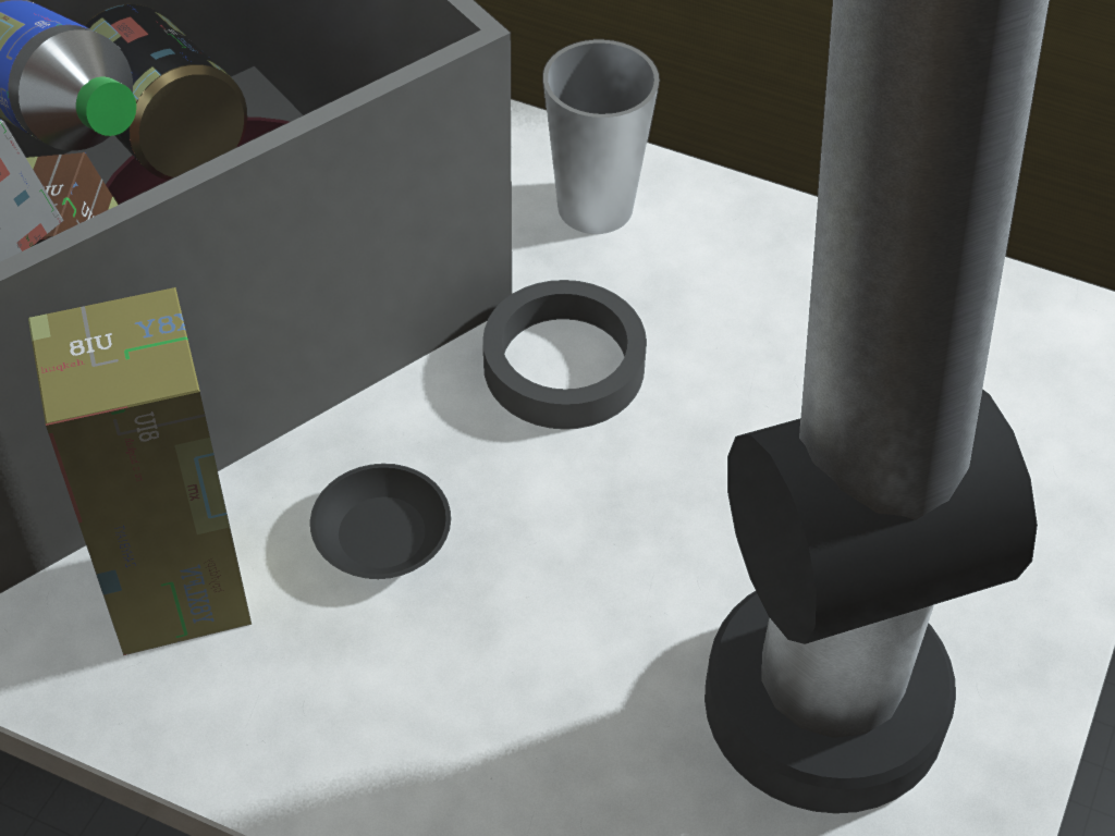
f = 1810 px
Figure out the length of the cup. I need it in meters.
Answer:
0.124
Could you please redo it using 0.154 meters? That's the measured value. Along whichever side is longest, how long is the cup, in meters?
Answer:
0.154
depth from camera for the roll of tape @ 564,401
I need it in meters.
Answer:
1.319
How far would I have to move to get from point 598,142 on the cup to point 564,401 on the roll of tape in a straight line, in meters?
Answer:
0.206
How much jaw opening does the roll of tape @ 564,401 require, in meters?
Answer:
0.12
